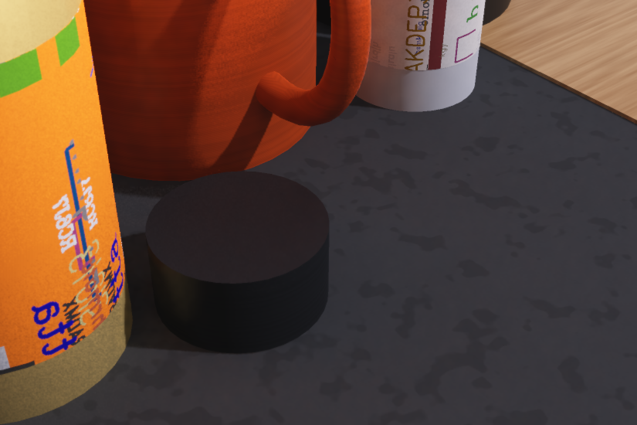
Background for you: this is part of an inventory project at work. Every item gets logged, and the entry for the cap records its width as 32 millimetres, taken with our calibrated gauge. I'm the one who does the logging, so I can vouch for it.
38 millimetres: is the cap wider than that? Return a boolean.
false

